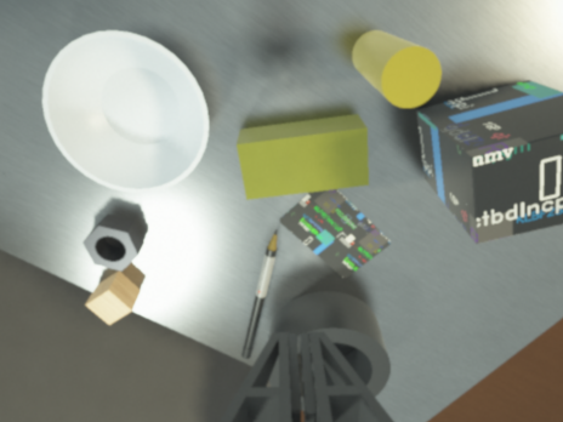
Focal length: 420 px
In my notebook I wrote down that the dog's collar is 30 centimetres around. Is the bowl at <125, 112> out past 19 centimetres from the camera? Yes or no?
yes
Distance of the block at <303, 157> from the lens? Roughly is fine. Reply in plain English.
29 centimetres.
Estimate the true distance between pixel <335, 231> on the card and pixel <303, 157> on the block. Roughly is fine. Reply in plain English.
It's about 9 centimetres.
